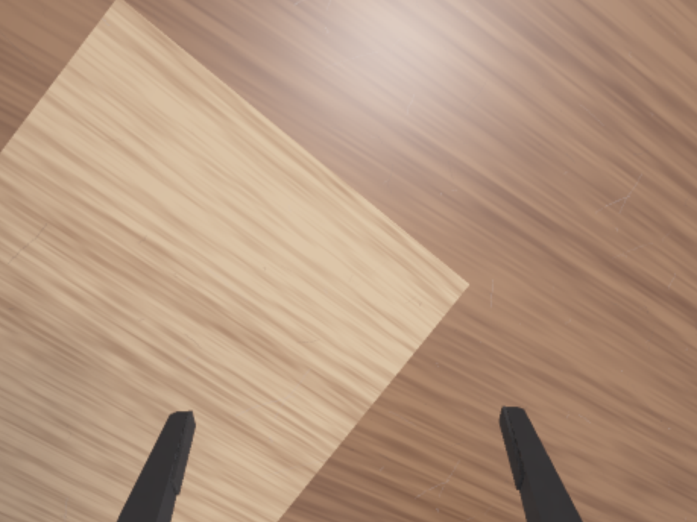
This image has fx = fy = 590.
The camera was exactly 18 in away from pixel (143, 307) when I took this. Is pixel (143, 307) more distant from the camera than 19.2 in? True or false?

false

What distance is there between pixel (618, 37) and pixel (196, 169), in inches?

14.2 in

